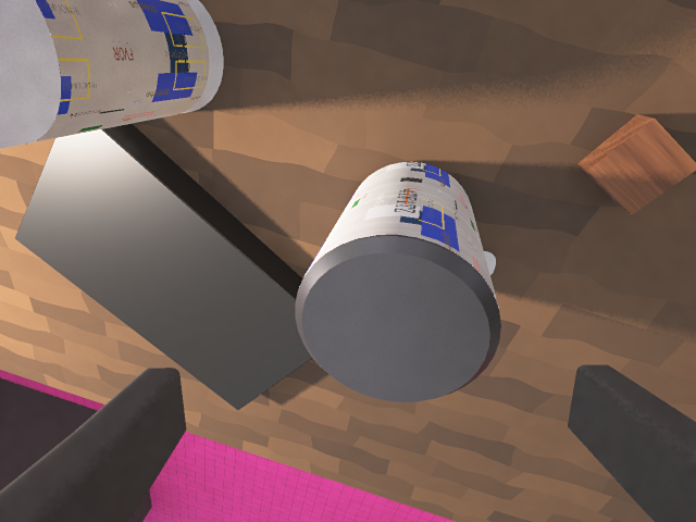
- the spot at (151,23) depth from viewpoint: 0.148 metres
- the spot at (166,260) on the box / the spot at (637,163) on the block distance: 0.274 metres
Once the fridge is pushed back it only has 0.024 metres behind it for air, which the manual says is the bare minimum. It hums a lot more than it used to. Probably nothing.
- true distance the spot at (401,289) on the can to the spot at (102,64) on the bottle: 0.131 metres
